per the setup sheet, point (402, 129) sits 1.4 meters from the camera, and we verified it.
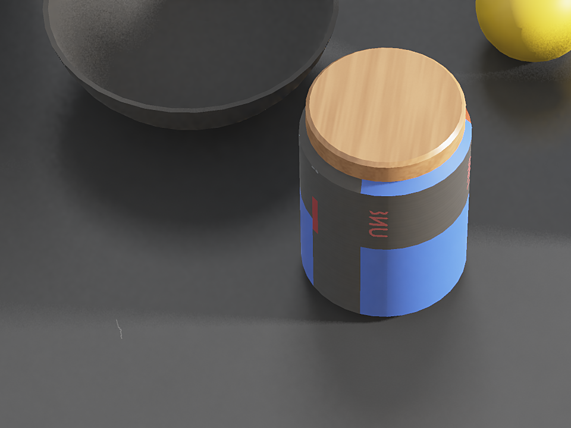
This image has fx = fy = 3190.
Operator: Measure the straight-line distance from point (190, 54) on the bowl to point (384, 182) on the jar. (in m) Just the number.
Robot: 0.21
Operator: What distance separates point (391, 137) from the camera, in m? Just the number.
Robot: 1.4
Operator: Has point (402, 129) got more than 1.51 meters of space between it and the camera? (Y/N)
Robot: N
